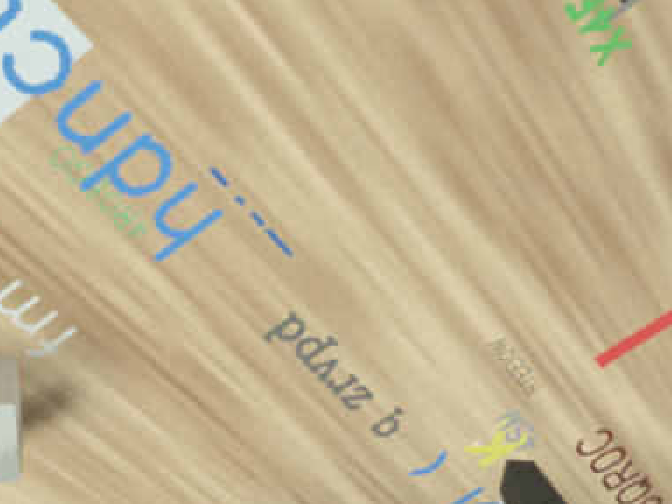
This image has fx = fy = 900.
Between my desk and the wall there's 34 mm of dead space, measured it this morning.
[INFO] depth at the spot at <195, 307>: 182 mm
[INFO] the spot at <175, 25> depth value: 149 mm
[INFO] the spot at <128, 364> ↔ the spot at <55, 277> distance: 27 mm
